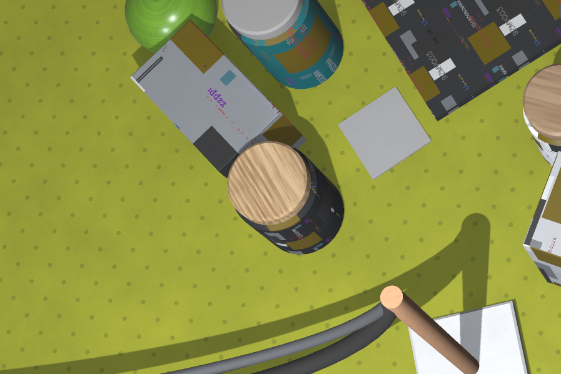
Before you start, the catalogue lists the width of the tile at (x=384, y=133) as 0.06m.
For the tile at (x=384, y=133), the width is 0.06m.
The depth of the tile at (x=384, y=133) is 1.51m.
